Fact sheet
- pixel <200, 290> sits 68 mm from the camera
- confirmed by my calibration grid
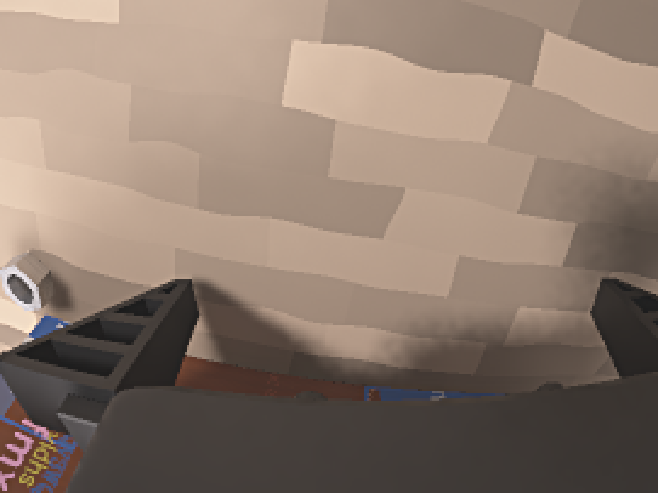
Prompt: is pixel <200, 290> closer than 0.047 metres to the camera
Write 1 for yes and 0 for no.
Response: 0

